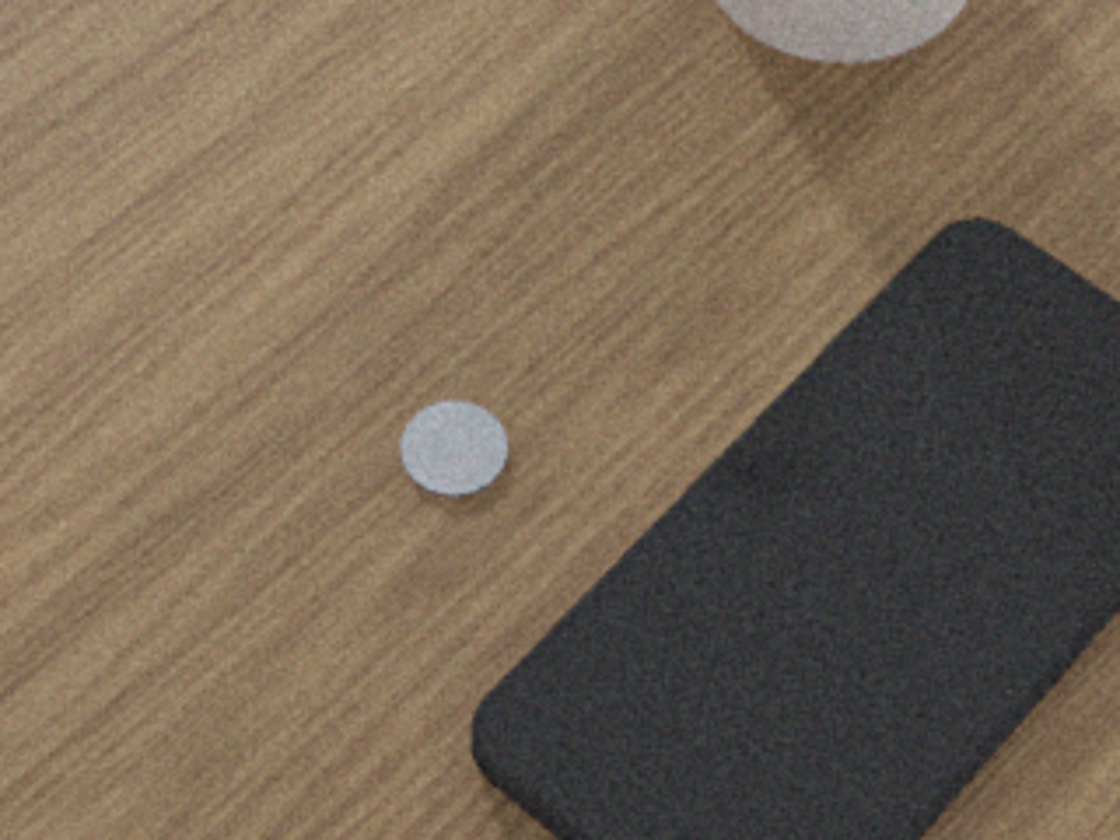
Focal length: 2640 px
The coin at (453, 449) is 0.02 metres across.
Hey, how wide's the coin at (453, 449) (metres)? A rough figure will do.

0.02 metres

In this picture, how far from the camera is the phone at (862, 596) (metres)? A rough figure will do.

0.48 metres

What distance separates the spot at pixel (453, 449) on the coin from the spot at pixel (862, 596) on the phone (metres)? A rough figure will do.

0.08 metres

